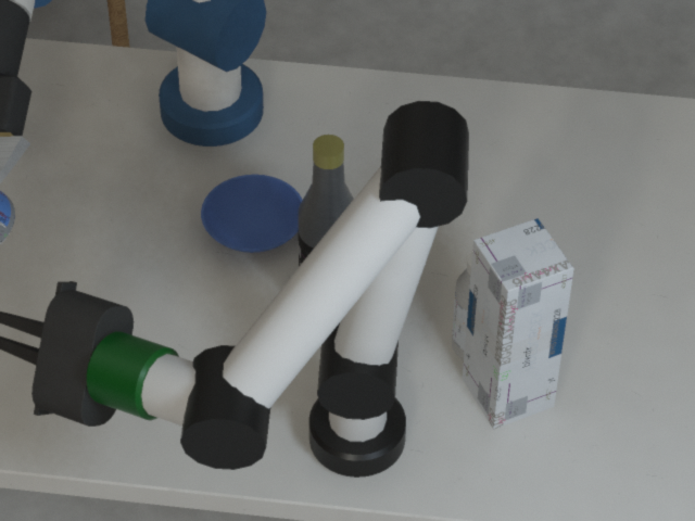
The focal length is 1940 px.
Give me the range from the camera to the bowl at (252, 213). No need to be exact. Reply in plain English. Looks like 2.1 m.
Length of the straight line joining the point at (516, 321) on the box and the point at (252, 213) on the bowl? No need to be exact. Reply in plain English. ~0.4 m
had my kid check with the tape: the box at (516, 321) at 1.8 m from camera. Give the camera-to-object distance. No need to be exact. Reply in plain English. It's 1.8 m away.
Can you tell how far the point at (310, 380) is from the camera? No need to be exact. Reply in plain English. 2 m from the camera.
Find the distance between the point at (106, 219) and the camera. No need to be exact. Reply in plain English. That's 2.1 m.
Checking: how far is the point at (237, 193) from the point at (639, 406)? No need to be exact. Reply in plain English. I get 0.5 m.
